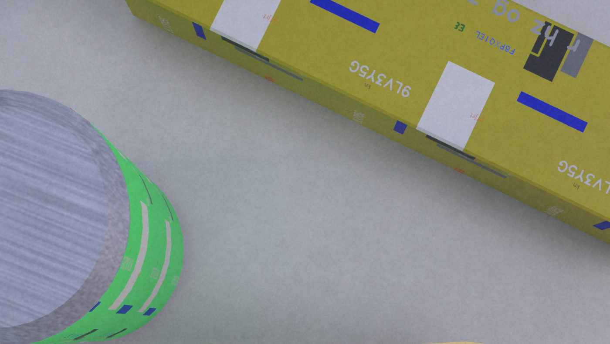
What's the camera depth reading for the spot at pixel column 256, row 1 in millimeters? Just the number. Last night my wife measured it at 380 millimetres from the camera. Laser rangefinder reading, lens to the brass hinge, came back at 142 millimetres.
380
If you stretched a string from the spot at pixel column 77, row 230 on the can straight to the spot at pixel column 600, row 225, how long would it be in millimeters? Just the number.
169
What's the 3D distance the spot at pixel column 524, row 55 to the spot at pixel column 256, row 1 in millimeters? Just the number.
75
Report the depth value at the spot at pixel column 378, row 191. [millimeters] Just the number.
413
